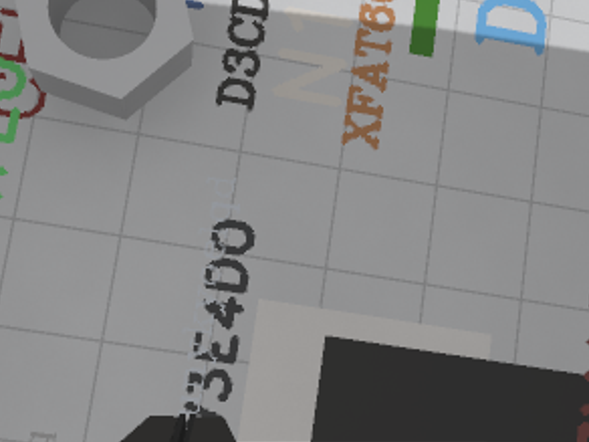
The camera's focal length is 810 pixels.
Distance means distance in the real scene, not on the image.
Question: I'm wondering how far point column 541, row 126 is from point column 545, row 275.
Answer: 40 millimetres.

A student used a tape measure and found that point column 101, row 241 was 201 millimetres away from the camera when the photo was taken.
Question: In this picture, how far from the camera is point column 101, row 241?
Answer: 201 millimetres.

